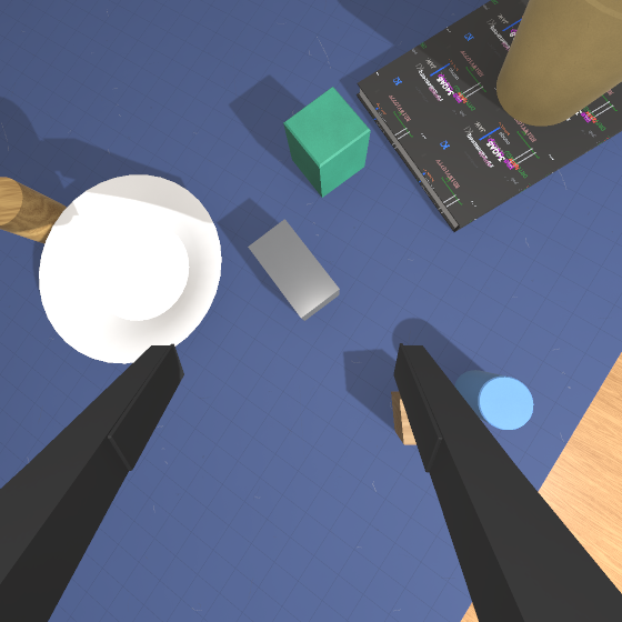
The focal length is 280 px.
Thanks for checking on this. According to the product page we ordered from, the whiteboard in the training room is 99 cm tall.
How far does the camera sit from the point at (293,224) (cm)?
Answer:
22 cm.
